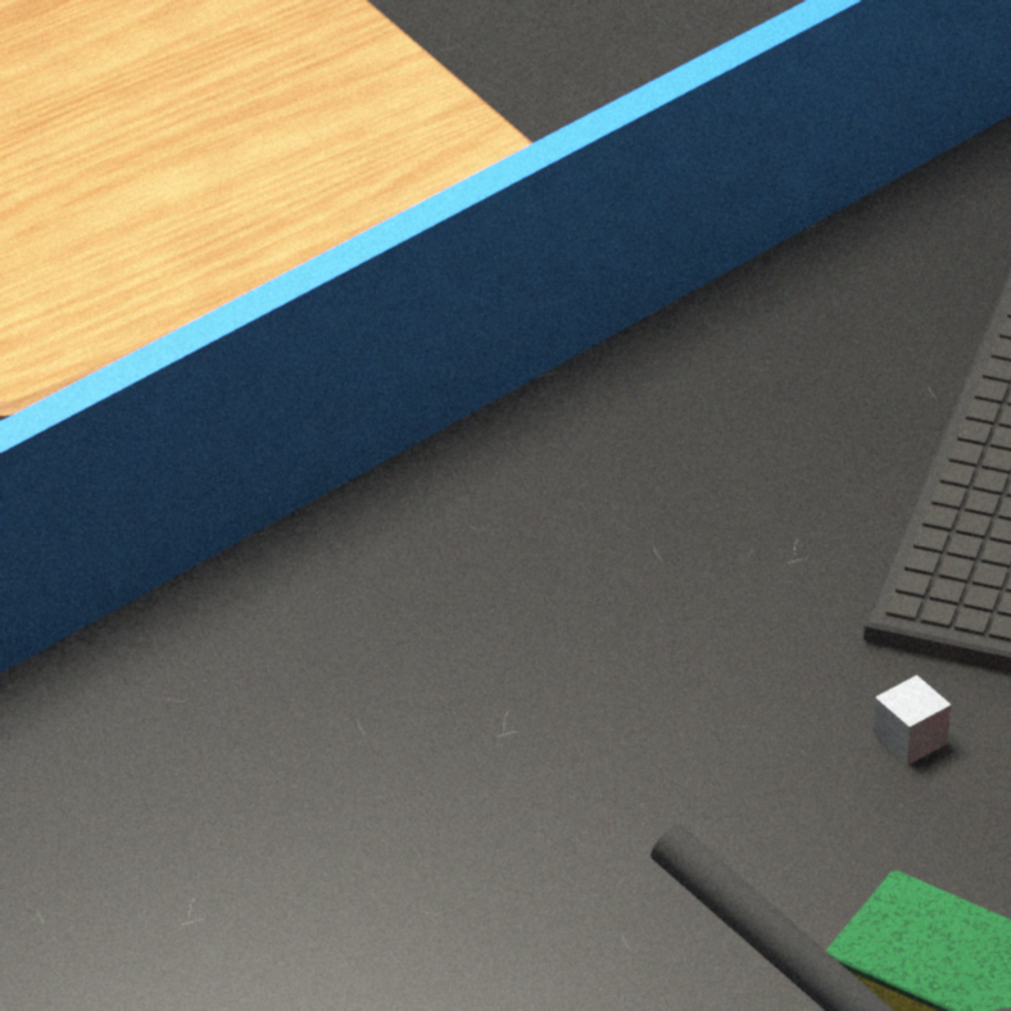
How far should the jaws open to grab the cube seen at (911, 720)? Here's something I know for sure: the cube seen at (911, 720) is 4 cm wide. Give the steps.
Physical size = 4.0 cm (given)
There's nothing to calculate: the width is 4.0 cm.
